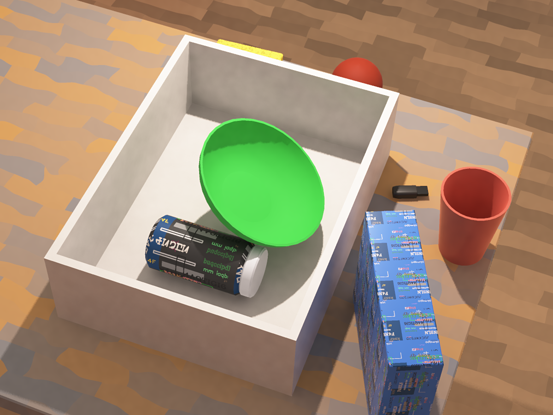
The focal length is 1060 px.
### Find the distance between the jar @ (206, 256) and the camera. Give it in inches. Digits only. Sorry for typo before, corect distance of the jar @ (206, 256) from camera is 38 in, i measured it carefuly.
38

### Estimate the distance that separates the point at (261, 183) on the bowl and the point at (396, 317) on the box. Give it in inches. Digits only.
10

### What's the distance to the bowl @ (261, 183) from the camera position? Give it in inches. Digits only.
40.8

